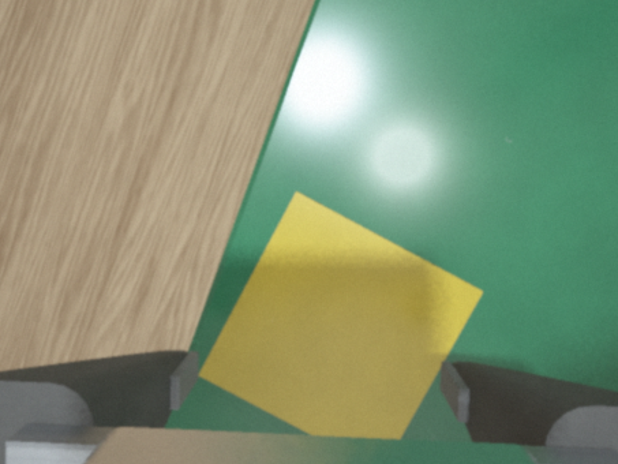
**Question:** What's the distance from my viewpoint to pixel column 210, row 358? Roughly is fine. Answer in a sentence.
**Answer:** Pixel column 210, row 358 sits 16 centimeters from the camera.

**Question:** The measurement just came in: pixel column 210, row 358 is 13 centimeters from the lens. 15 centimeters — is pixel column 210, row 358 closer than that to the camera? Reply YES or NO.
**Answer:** YES.

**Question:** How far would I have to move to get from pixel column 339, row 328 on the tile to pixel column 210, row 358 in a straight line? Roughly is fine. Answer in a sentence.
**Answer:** The Euclidean distance from pixel column 339, row 328 on the tile to pixel column 210, row 358 measures 3 centimeters.

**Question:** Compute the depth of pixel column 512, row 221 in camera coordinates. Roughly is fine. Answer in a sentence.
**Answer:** Along the camera's viewing axis, pixel column 512, row 221 is 13 centimeters out.

